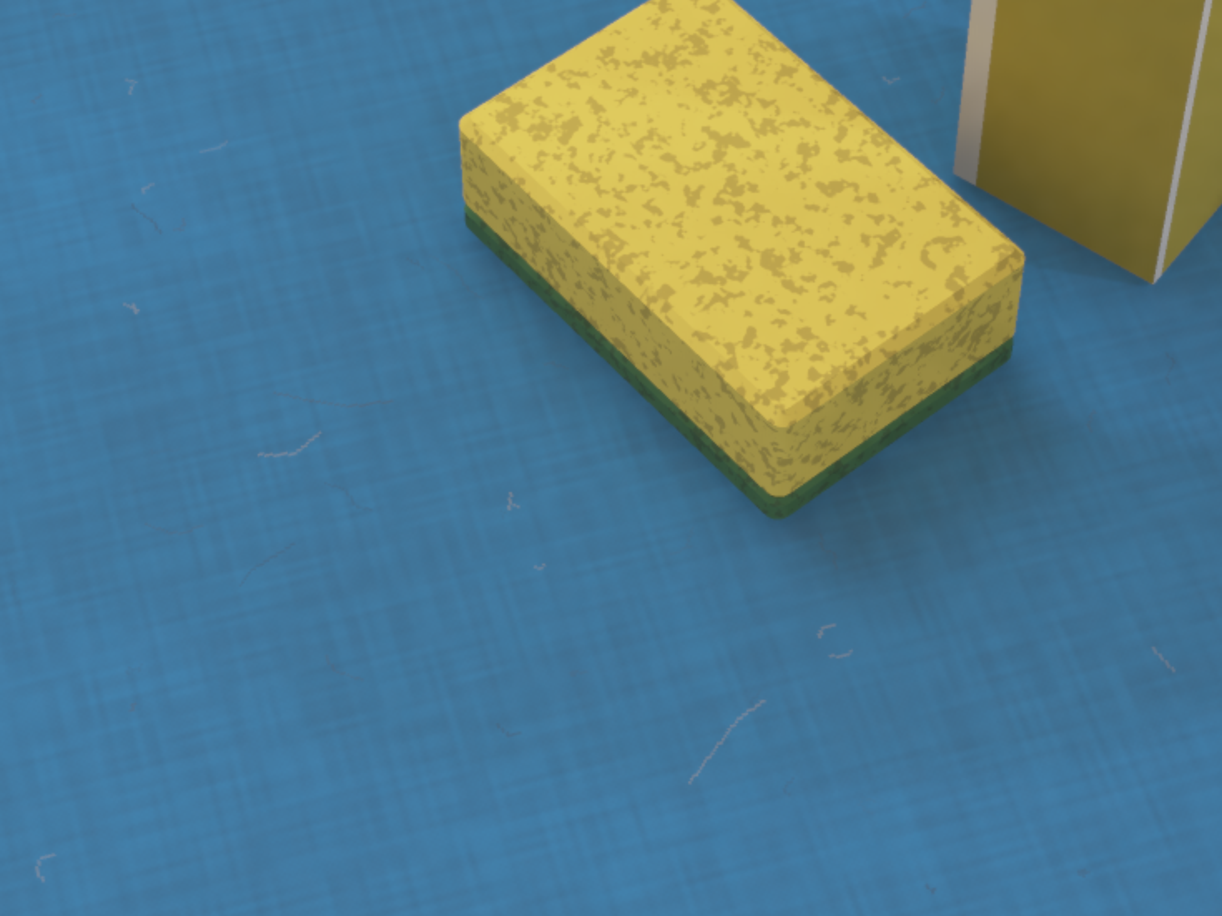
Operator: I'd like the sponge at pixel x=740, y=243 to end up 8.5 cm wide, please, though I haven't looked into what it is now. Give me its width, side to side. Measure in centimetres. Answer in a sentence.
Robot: The sponge at pixel x=740, y=243 has a width of 6.3 cm.
